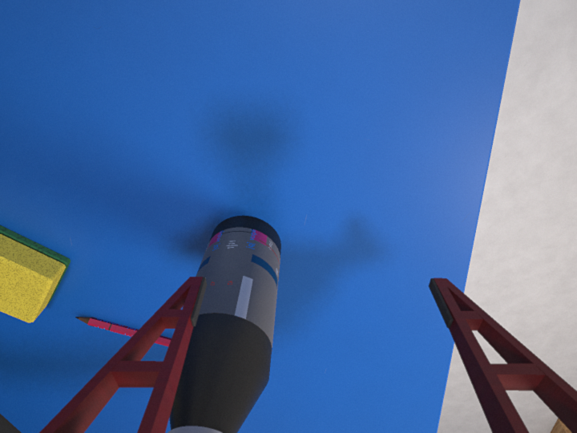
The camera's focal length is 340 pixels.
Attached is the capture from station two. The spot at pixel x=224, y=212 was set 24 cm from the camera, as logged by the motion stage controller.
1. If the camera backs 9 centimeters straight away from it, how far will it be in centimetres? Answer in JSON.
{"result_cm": 33}
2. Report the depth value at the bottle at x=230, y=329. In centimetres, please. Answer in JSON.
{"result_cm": 16}
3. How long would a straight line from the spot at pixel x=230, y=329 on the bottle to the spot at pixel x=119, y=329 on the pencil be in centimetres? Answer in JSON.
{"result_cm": 19.6}
